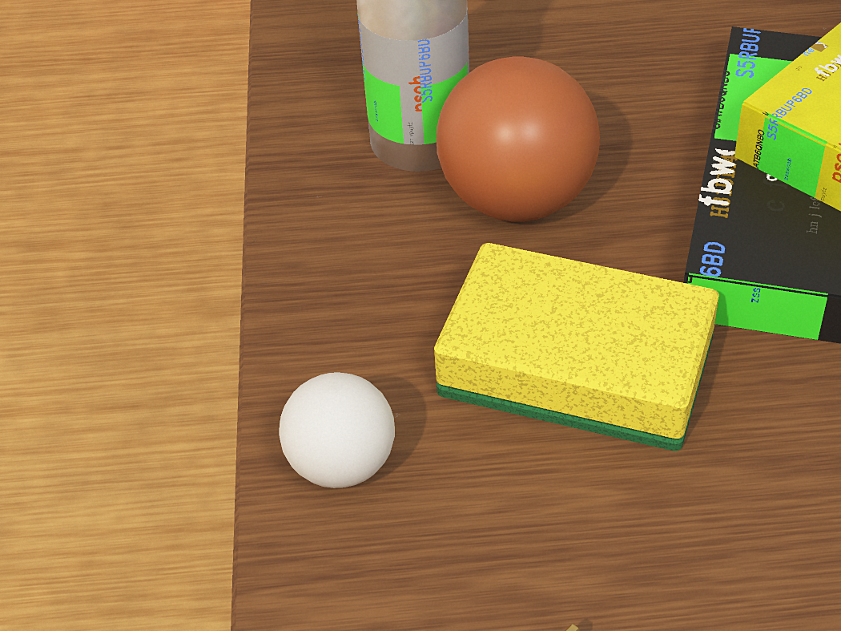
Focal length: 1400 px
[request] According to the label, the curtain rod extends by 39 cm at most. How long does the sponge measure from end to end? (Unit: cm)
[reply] Around 9.4 cm long.
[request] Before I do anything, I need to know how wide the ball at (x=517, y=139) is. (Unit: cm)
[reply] roughly 6.5 cm
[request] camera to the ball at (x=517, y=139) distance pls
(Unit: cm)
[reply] 53.7 cm from the camera.
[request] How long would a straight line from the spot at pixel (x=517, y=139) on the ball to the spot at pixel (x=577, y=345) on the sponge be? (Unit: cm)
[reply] My estimate is 8.9 cm.
